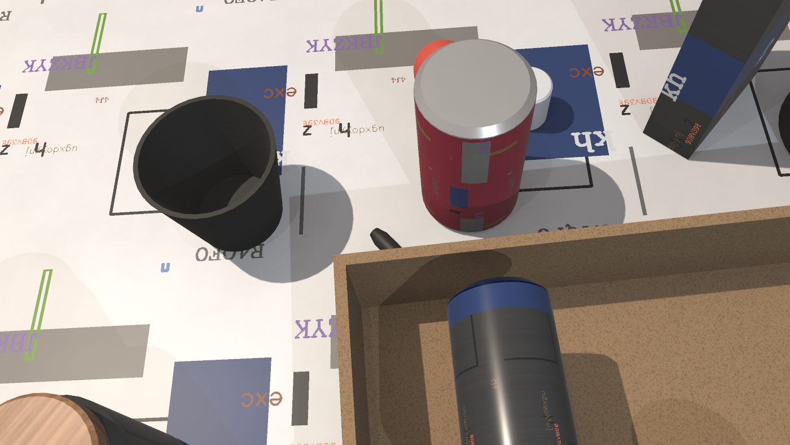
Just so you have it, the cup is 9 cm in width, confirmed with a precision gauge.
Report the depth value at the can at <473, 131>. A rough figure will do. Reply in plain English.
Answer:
That's 33 cm.
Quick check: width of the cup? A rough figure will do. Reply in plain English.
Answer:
It's 9 cm, as stated.
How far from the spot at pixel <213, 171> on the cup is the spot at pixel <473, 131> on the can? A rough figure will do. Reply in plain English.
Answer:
Straight line: 20 cm.
